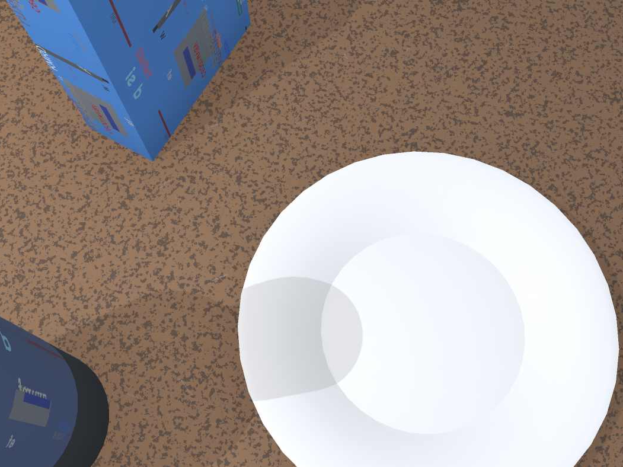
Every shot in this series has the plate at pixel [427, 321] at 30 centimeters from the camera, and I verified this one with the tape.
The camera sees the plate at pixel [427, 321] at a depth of 30 centimeters.
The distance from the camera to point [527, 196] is 30.5 centimeters.
